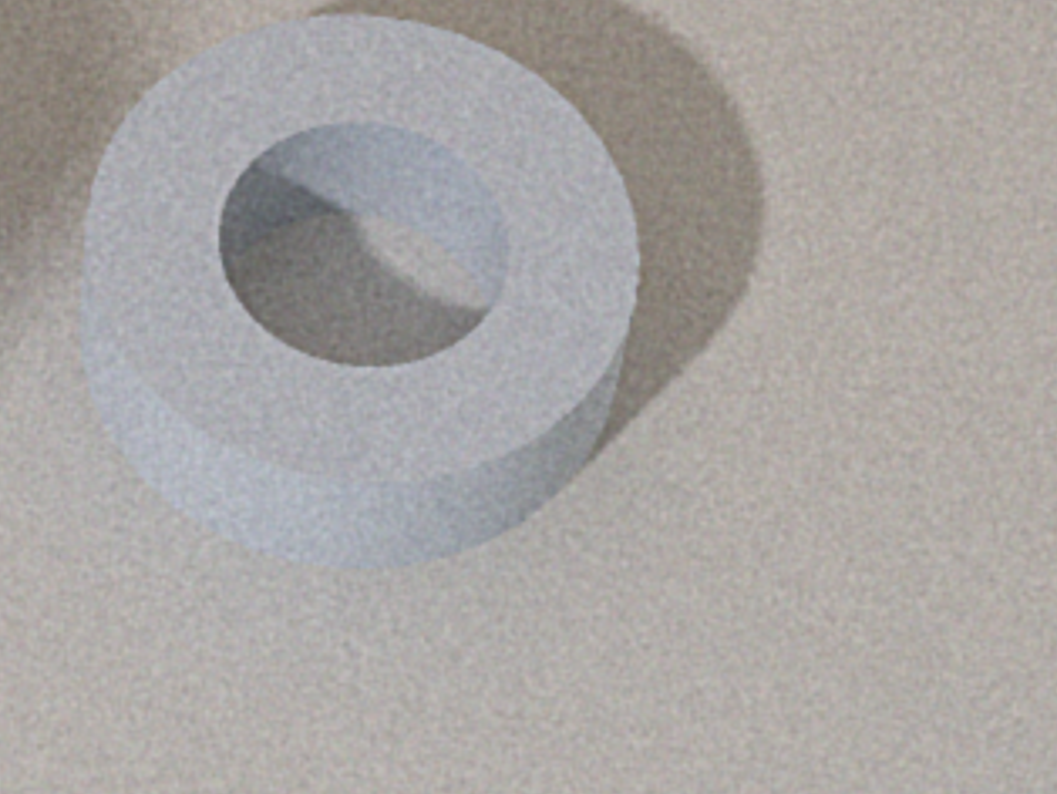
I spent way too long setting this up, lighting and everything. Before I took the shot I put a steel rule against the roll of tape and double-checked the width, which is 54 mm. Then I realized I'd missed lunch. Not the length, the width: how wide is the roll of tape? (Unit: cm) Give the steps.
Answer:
Physical size ~ 5.4 cm (from the question)
No estimate is needed, so the answer is 5.4 cm.
